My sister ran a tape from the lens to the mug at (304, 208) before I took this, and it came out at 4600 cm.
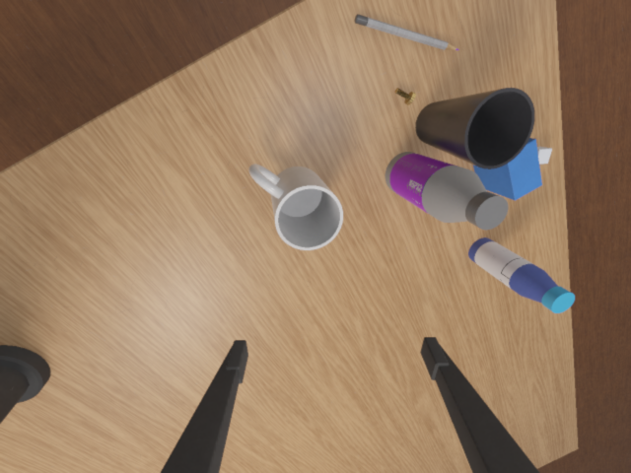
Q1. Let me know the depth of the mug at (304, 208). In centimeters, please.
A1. 4600 cm can't be right. It looks like about 36.9 cm.

